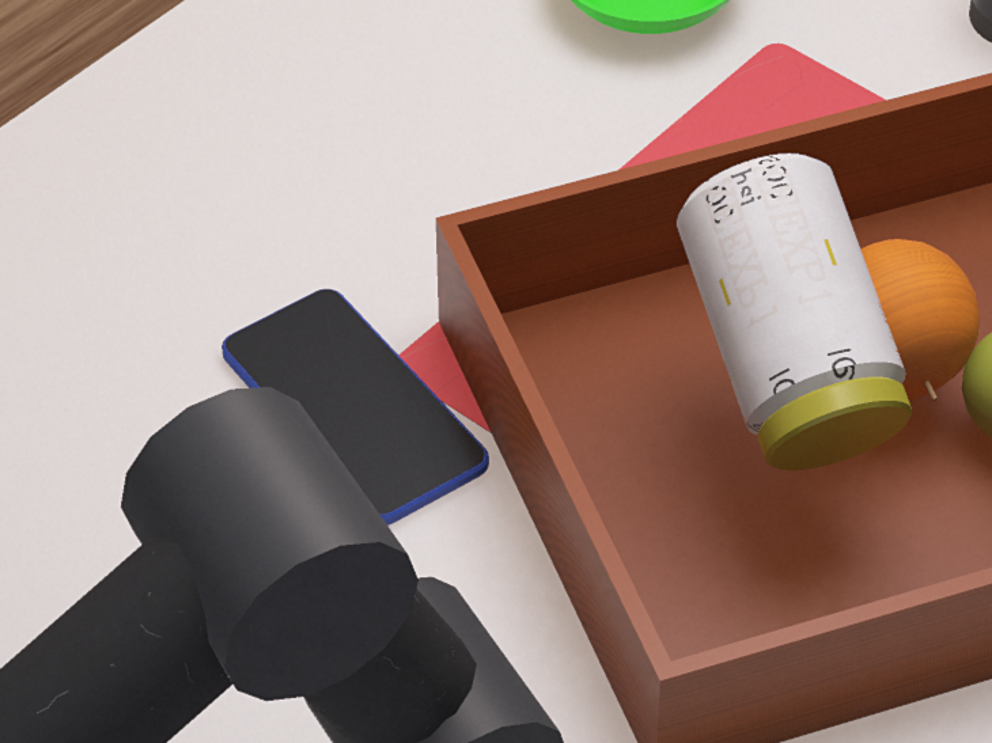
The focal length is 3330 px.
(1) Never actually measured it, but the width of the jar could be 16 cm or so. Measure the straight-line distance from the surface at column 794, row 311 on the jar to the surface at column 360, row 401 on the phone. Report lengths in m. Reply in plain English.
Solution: Just about 0.24 meters.
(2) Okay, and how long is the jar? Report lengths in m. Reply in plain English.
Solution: Probably 0.14 meters.
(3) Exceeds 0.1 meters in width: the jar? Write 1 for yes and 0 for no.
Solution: 0
